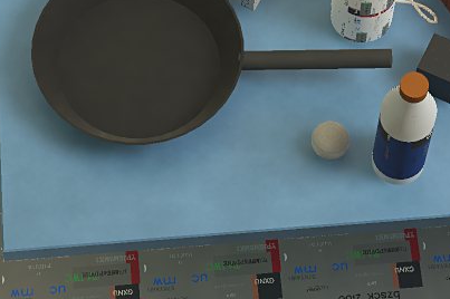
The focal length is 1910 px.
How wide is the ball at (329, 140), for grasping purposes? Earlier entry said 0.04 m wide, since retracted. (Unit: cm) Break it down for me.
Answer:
Distance from the camera ≈ 212.7 cm
Edge pixels: (312, 140), (348, 140)
Size in the image = 348 - 312 = 36 px
True size = distance from the camera × size in the image / focal length = 212.7 × 36 / 1910 = 4.0 cm
